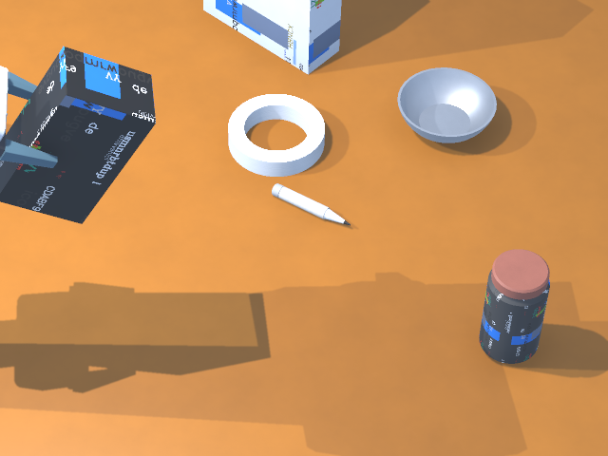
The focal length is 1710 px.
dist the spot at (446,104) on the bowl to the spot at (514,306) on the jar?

0.4 metres.

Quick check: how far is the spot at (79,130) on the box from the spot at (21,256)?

0.35 metres.

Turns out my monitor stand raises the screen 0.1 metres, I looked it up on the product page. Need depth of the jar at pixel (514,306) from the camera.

1.72 metres.

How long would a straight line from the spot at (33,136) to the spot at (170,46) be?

0.55 metres.

